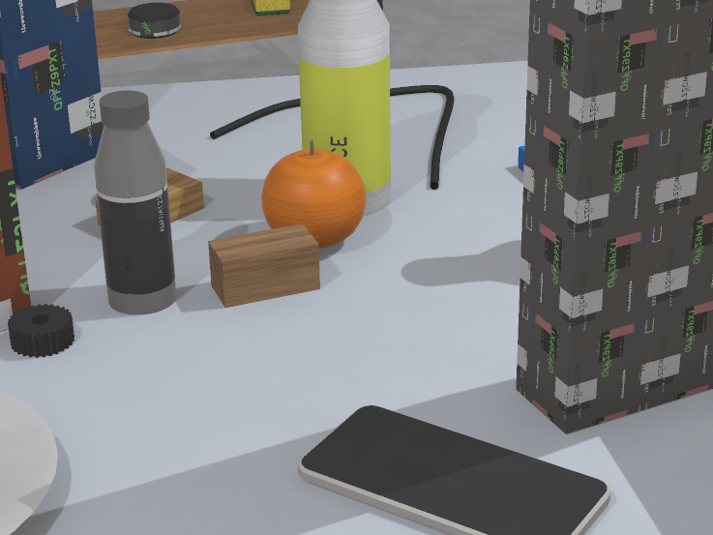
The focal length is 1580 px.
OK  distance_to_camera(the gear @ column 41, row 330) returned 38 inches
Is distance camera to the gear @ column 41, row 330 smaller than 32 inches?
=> Nope.
